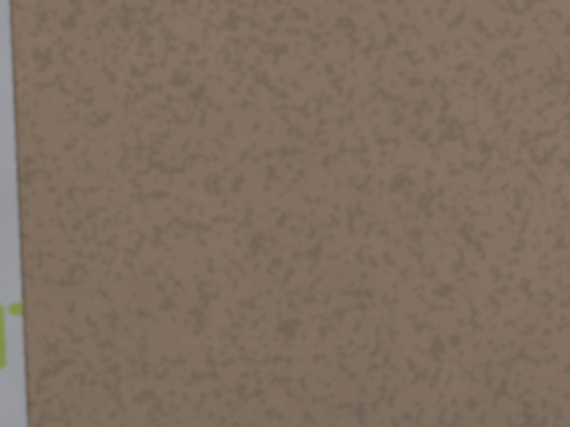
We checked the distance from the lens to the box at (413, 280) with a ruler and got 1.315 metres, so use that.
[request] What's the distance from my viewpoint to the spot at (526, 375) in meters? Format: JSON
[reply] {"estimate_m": 1.313}
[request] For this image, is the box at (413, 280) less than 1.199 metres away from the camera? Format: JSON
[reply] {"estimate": false}
